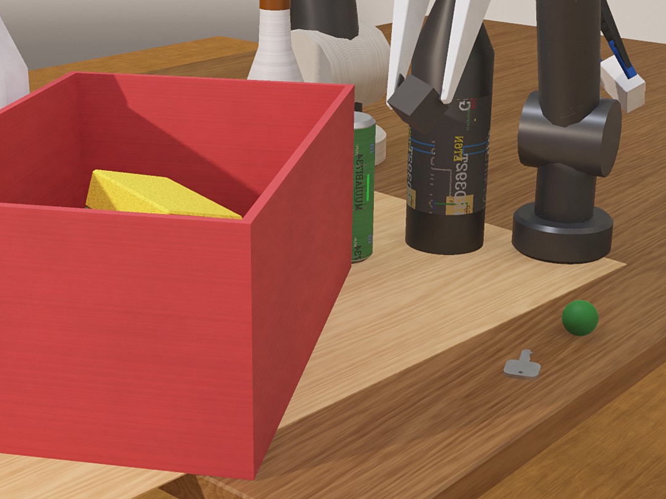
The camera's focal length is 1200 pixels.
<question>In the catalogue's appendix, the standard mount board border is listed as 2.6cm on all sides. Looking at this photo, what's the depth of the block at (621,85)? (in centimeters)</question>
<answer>115.6</answer>
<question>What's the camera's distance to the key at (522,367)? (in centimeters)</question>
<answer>90.1</answer>
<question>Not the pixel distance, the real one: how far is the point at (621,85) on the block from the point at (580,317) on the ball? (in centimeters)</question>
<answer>30.8</answer>
